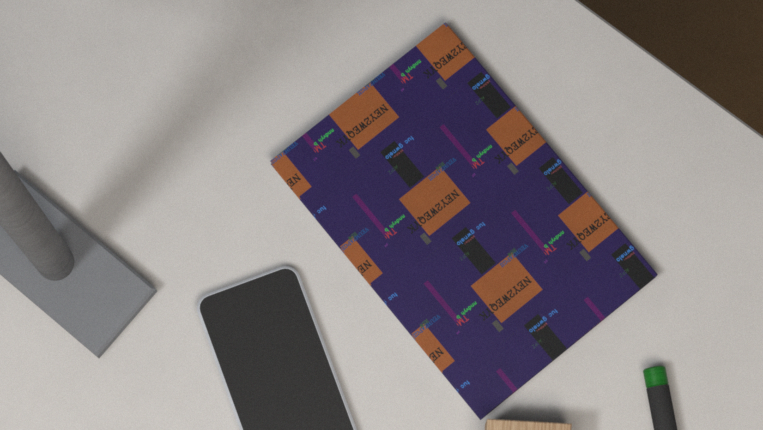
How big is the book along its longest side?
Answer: Along its longest axis, the book measures 0.23 metres.
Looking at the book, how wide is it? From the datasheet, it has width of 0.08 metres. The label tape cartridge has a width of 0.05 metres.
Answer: The width of the book is 0.08 metres.
